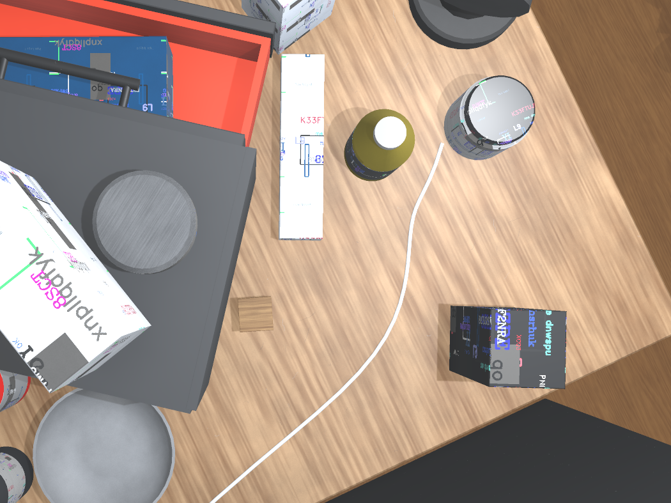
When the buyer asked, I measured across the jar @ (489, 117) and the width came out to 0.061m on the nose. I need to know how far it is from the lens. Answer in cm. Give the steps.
Actual size = 6.1 cm, as given
Opposite edges: (471, 86), (506, 148)
Size in the image = √((506 - 471)² + (148 - 86)²) = 71 px
Focal length ≈ 1030 px
Distance from the camera = focal length × actual size / size in the image = 1030 × 6.1 / 71 = 88.5 cm
